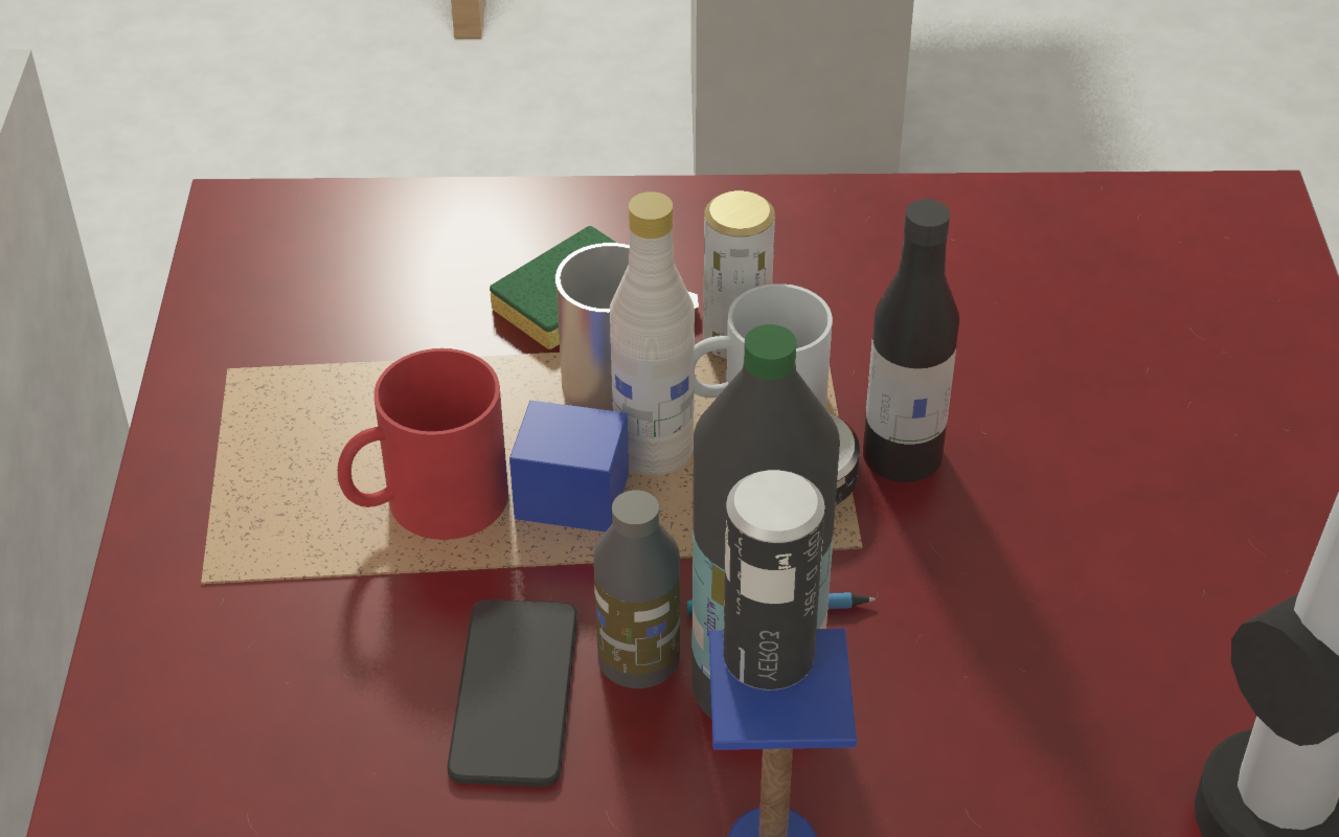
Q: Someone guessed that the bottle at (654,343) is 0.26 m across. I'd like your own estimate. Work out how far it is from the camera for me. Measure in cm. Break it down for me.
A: Physical size ~ 5.9 cm
Opposite edges: (610, 333), (694, 333)
Size in the image = 694 - 610 = 84 px
Focal length ~ 2080 px
Distance = focal length * physical size / size in the image = 2080 * 5.9 / 84 = 146.1 cm
